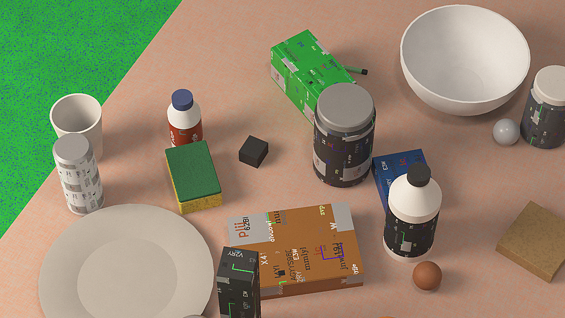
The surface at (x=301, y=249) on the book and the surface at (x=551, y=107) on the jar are 0.41 metres apart.
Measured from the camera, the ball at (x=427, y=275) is 1.5 metres away.
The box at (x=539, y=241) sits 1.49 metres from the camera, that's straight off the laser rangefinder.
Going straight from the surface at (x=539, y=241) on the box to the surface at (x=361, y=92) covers 0.31 metres.
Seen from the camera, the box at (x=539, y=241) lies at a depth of 1.49 metres.
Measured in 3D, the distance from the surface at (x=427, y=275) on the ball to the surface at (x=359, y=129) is 0.21 metres.
